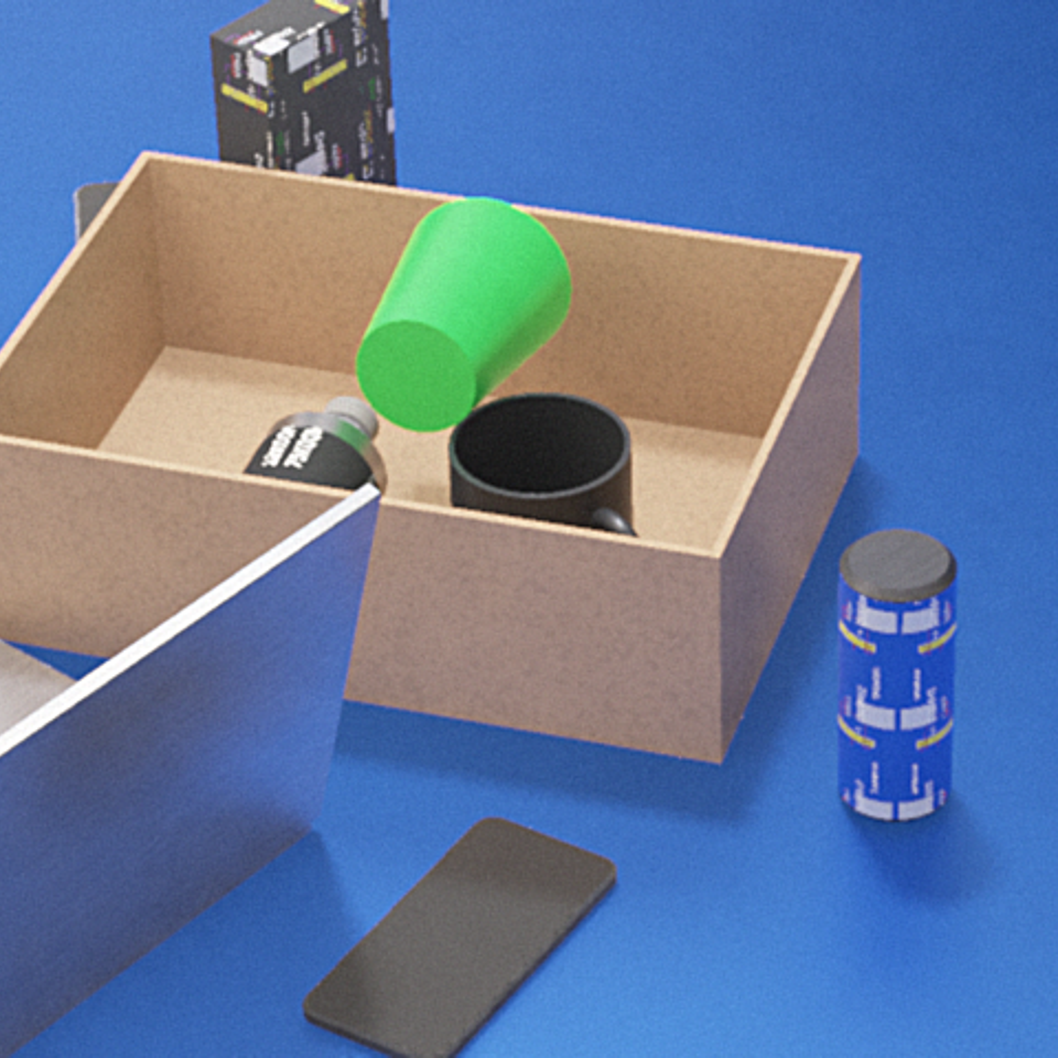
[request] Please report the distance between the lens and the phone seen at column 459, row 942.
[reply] 2.11 m
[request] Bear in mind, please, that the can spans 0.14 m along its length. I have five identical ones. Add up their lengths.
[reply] 0.7 m
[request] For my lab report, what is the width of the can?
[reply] 0.05 m
